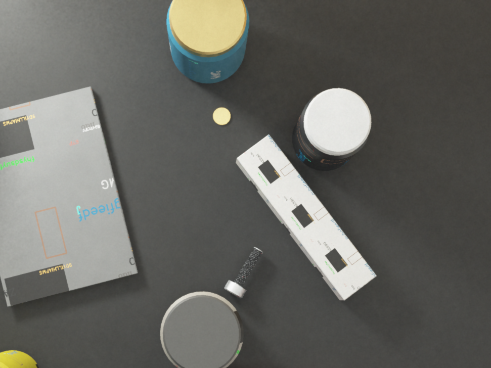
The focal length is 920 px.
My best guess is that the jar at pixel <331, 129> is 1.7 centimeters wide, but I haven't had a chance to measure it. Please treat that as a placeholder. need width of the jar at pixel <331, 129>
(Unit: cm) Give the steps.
Depth ≈ 93.6 cm
Endpoints: (306, 104), (355, 153)
Size in pixels = sqrt((355 - 306)^2 + (153 - 104)^2) = 69 px
Physical size = depth * size in pixels / focal length = 93.6 * 69 / 920 = 7.0 cm
